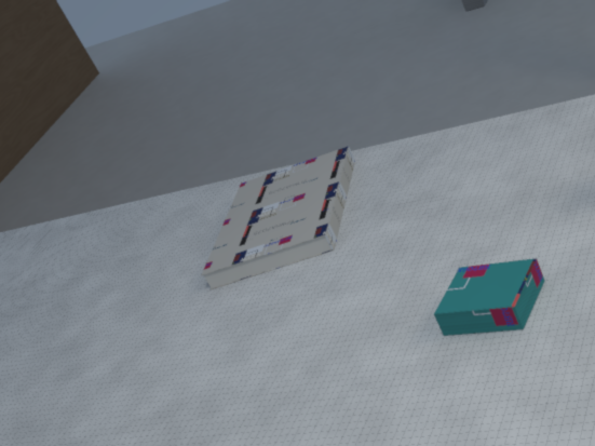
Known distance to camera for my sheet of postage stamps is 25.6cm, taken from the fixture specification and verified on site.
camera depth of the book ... 125.1cm
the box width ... 9.4cm
